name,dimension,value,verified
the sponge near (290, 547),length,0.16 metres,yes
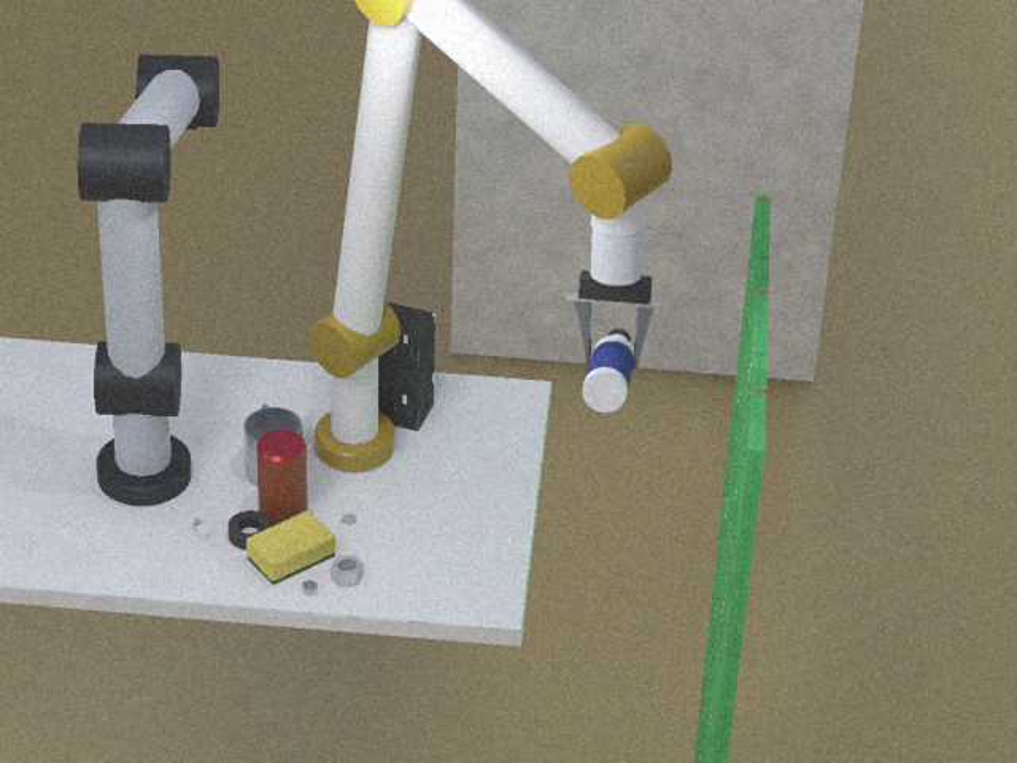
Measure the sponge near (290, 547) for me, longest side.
0.16 metres.
